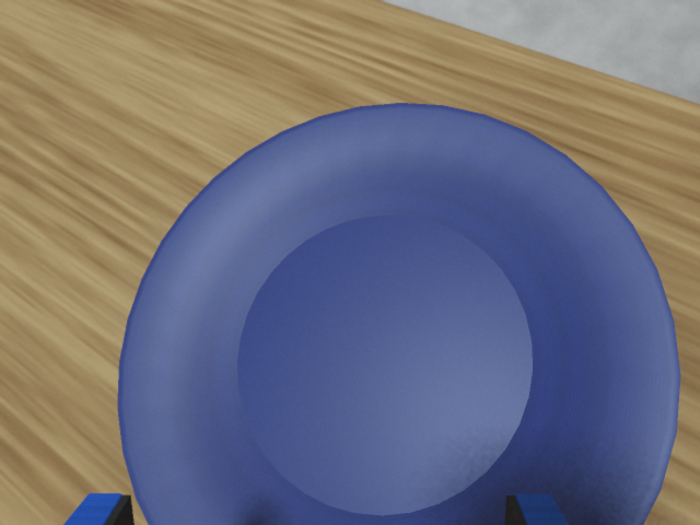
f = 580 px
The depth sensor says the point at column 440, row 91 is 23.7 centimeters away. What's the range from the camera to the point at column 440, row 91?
23.7 centimeters.
